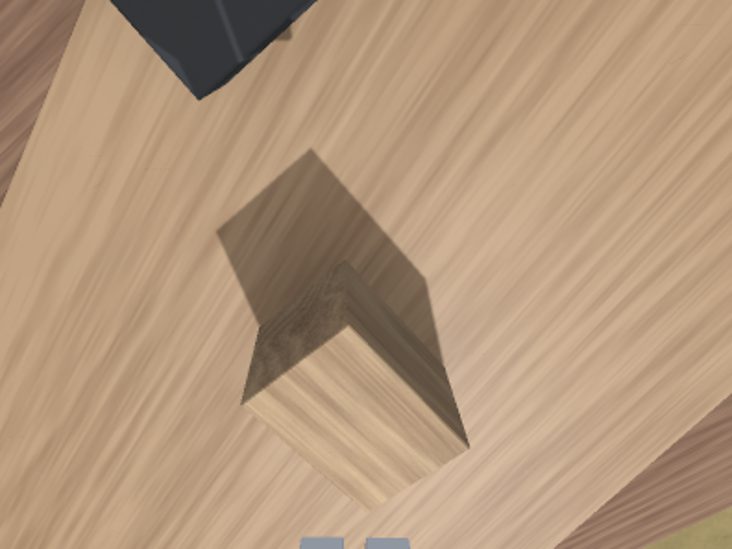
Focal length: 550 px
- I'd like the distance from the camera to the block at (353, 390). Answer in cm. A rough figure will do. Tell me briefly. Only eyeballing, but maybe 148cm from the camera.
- Roughly 19cm.
